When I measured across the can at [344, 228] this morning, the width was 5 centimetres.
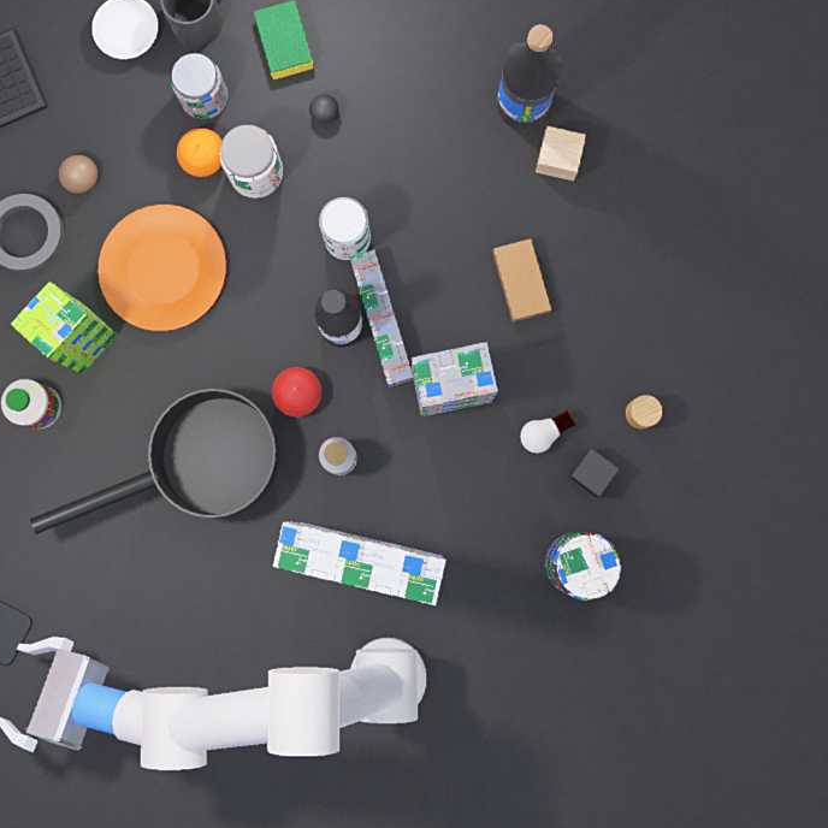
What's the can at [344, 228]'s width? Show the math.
Physical size ≈ 5.0 cm (given)
So the width is 5.0 cm.
